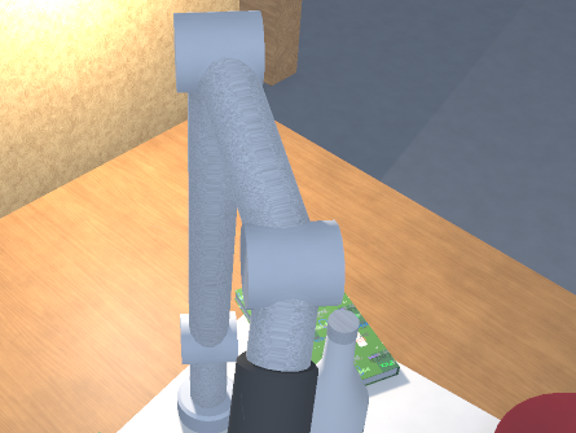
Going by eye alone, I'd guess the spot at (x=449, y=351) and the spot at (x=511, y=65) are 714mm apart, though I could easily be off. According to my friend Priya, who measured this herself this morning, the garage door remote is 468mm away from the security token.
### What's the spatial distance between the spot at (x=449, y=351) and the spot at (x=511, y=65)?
Approximately 2331mm

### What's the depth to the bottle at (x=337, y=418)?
Approximately 908mm

